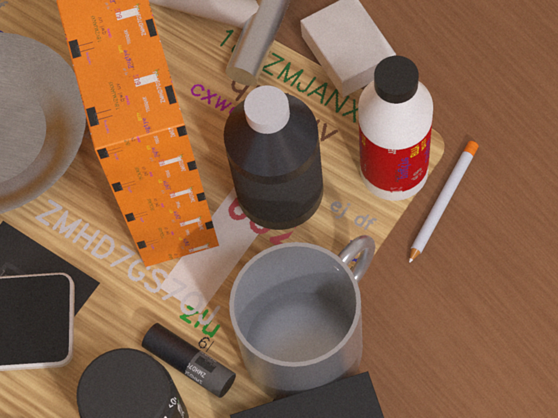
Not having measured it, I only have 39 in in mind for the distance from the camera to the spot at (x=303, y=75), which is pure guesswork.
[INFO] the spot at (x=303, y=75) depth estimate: 43.3 in
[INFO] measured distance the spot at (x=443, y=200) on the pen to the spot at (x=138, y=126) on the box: 11.1 in
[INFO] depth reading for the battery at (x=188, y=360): 39 in
